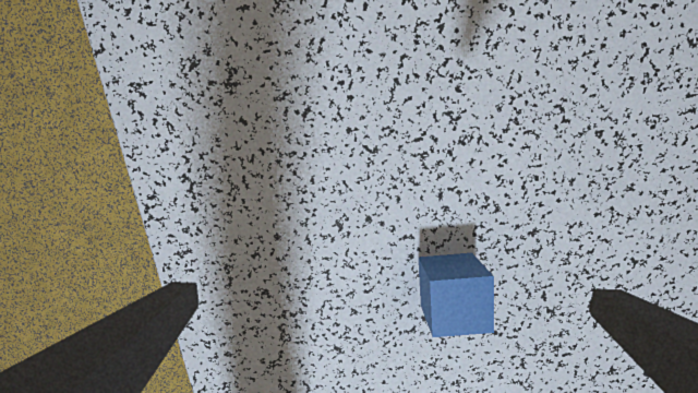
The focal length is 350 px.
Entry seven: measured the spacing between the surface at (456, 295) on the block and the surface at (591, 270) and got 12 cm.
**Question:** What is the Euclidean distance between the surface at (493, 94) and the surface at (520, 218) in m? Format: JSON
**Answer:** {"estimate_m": 0.091}

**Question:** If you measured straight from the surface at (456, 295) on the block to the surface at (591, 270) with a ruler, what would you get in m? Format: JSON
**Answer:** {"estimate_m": 0.12}

